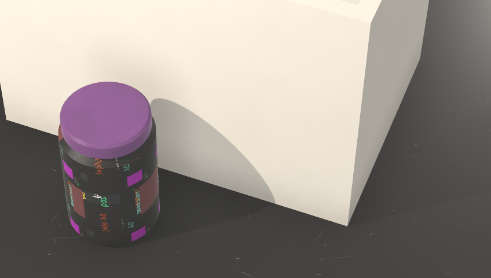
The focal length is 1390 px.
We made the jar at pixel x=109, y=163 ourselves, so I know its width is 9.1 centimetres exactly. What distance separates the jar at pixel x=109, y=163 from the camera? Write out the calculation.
Actual size ≈ 9.1 cm (as stated)
Edges: (62, 165), (157, 160)
Size in pixels = √((157 − 62)² + (165 − 160)²) = 95 px
Distance from the camera = focal length × actual size ÷ size in pixels = 1390 × 9.1 ÷ 95 = 133.1 cm
